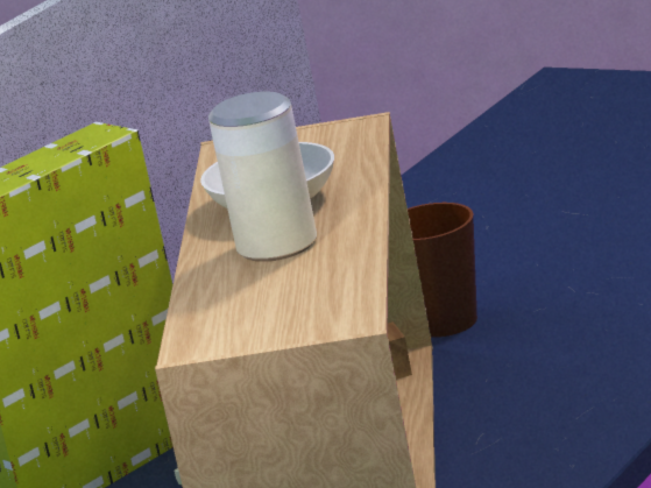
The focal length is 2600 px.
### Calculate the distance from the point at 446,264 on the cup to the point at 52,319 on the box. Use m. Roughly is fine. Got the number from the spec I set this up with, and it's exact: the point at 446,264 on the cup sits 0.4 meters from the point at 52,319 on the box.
0.4 meters.

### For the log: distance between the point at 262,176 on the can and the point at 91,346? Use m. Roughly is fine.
~0.3 meters.

